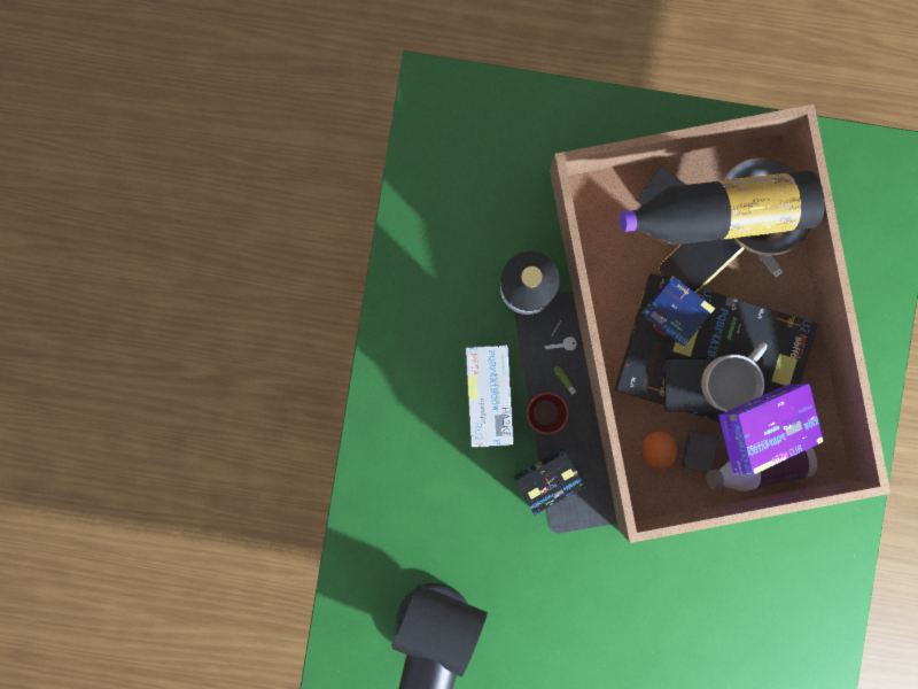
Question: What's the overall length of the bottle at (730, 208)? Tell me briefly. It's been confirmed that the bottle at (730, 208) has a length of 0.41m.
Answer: From what you told me, 0.41m.

